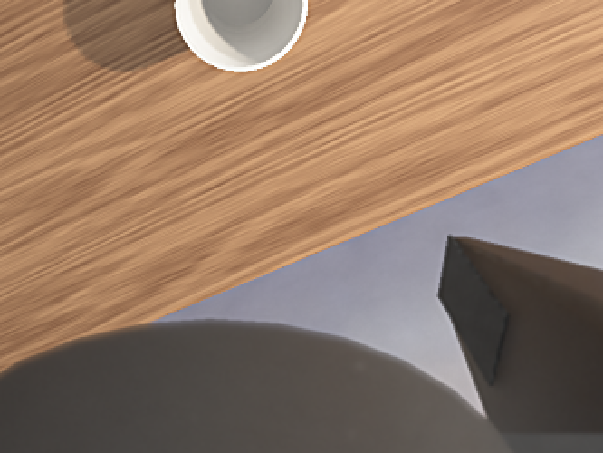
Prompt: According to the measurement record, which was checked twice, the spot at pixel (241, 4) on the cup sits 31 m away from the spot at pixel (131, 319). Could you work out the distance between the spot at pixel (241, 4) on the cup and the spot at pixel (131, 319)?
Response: It looks closer to 31 centimeters, so I'd double-check that 31 m.

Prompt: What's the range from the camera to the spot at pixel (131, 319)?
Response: 57.5 centimeters

